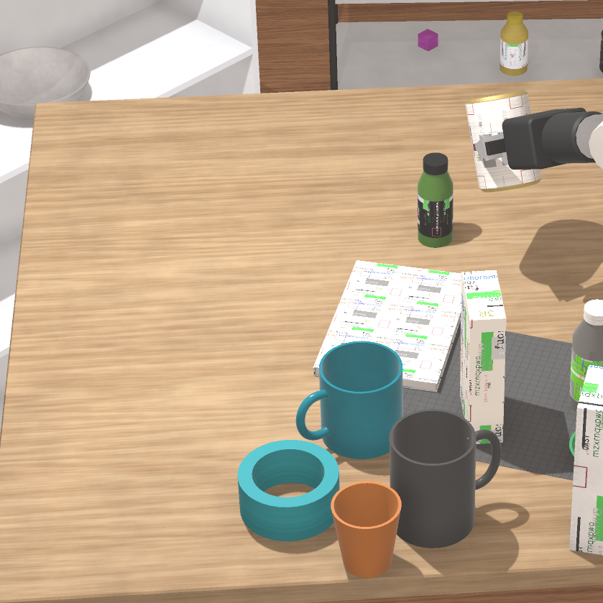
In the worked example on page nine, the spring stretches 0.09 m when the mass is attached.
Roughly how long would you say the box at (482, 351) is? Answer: approx. 0.17 m
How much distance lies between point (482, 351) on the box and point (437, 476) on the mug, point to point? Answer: approx. 0.17 m
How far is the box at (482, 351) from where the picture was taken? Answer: approx. 2.33 m
